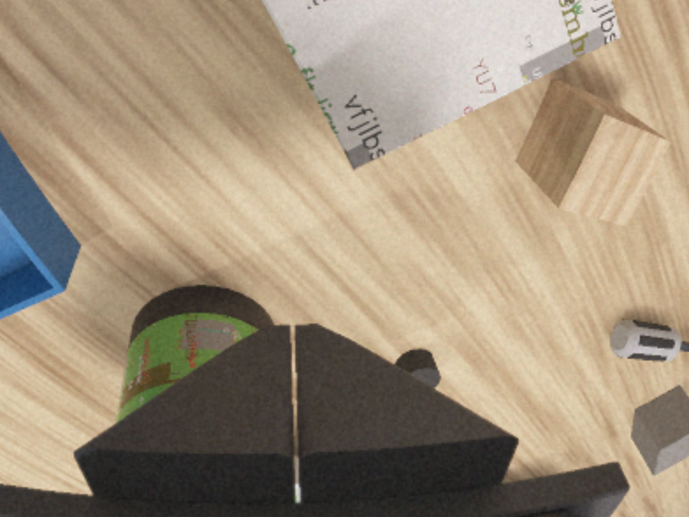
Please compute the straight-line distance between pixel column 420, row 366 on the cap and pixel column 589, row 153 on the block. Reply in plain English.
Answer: 4.3 inches or so.
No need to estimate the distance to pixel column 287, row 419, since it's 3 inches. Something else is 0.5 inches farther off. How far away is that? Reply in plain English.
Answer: Going by the figure you gave, it's 3.5 inches.
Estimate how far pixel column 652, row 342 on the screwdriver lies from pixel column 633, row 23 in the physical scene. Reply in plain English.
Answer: It comes to 5.8 inches.
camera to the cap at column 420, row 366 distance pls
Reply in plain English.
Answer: That's 8.7 inches.
